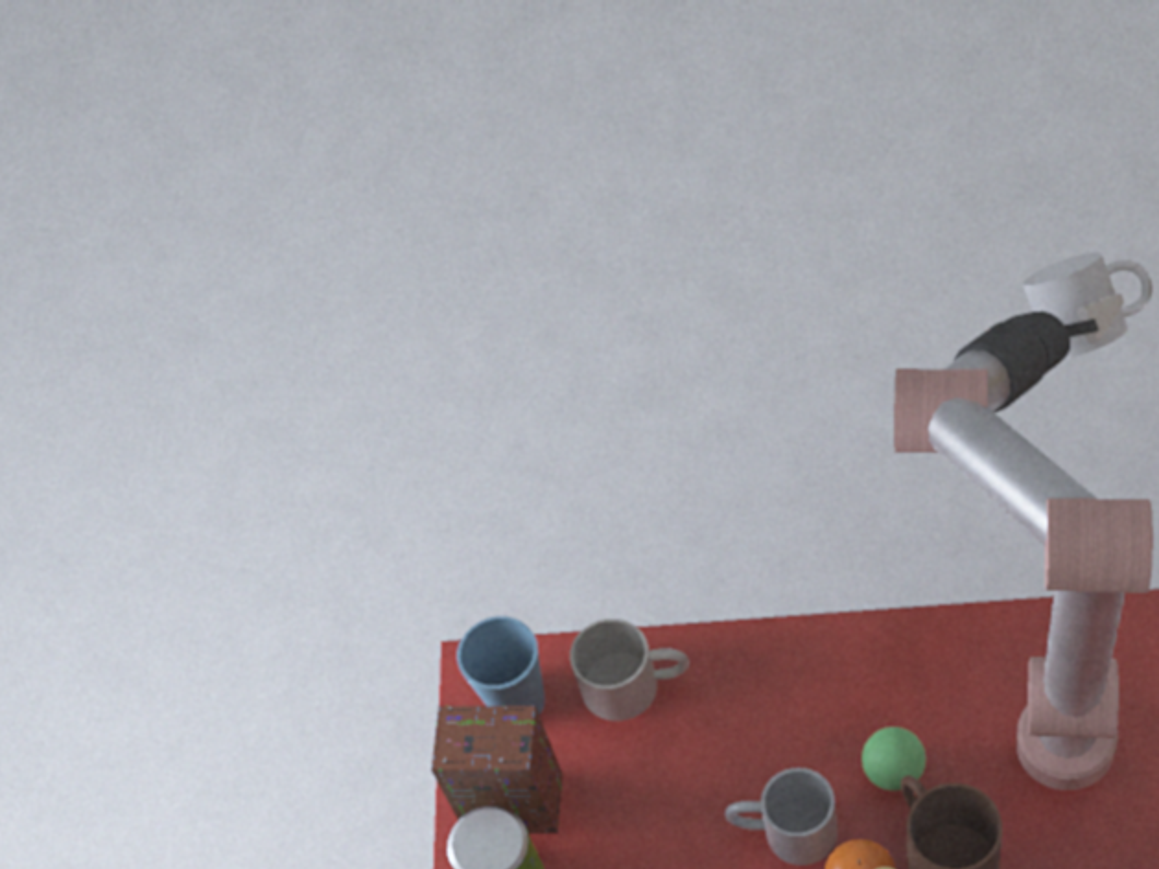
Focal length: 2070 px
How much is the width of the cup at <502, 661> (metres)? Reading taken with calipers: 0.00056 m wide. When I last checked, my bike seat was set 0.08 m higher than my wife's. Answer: It looks closer to 0.08 m, so I'd double-check that 0.00056 m.
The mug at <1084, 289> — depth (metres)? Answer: 1.91 m
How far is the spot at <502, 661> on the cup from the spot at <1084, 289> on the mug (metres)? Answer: 0.68 m
